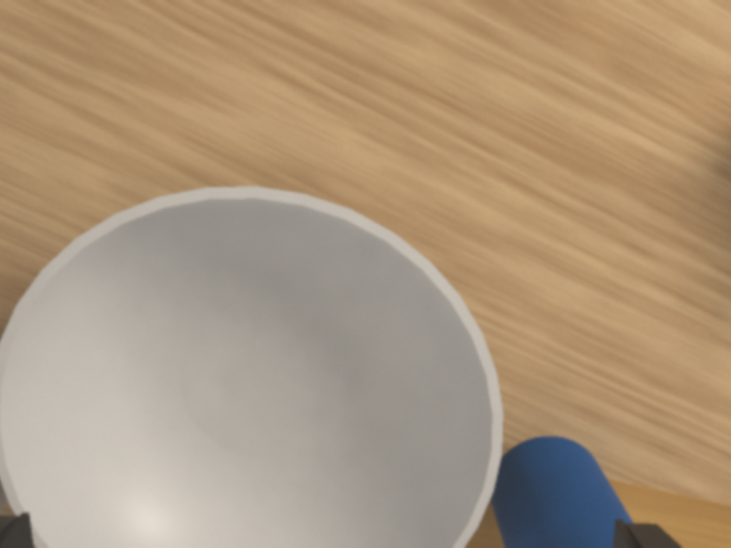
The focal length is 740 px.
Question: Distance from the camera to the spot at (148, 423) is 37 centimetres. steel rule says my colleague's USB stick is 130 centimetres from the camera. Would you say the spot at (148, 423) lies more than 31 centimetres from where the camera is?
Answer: yes

